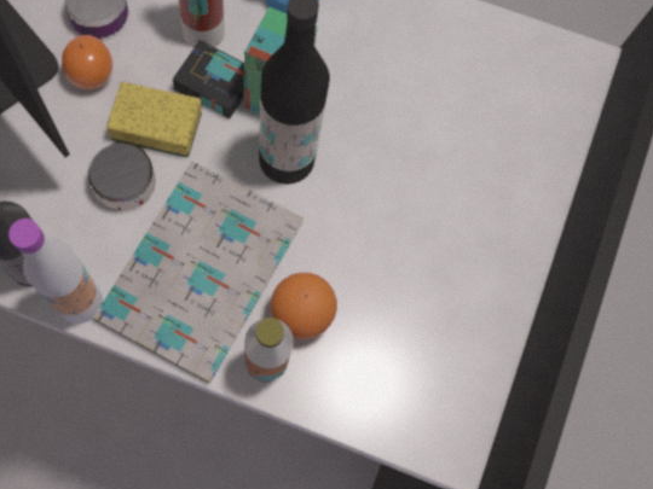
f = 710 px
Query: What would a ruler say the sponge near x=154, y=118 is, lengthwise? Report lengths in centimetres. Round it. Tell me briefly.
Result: 12 cm end to end.
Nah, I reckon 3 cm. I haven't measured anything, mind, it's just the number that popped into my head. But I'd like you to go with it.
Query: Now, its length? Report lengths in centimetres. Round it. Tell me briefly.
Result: I make the sponge near x=154, y=118 about 12 cm.
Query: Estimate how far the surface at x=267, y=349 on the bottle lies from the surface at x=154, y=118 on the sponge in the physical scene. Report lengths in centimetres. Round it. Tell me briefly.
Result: My estimate is 38 cm.
